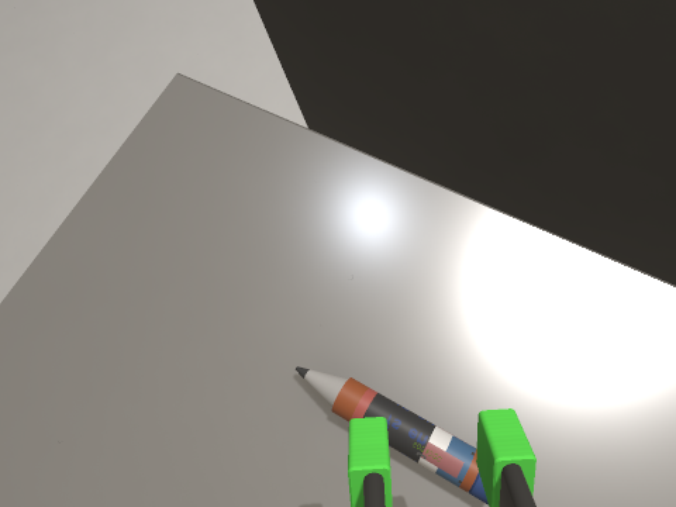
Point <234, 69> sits 116.9 cm from the camera.
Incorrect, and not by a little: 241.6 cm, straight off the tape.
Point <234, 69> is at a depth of 241.6 cm.
